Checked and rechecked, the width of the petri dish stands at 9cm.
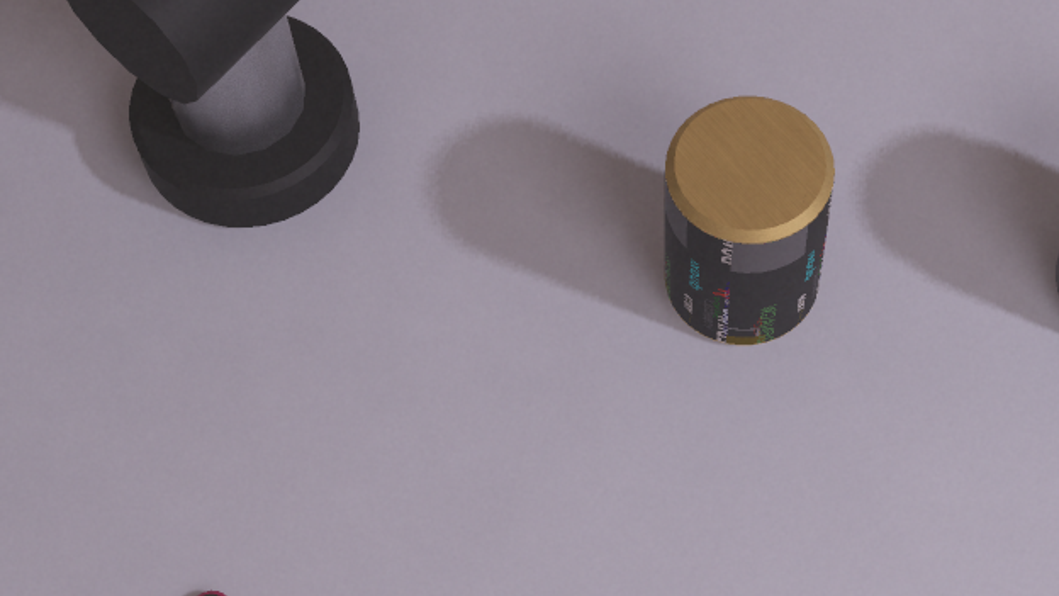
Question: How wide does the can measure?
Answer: roughly 7.1cm

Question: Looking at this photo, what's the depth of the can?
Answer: roughly 94.4cm

